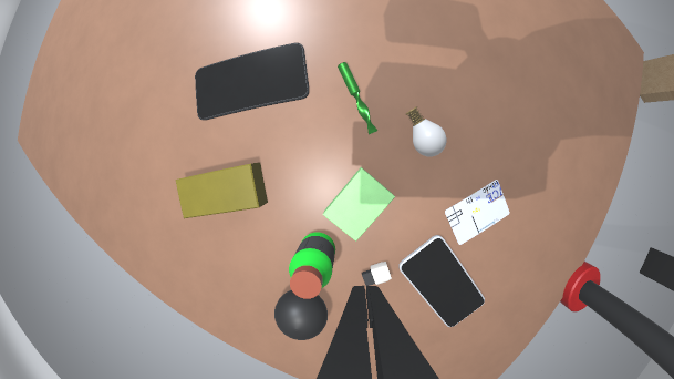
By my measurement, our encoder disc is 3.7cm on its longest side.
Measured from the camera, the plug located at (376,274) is 31.6cm away.
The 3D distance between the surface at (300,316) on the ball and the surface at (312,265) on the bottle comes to 8cm.
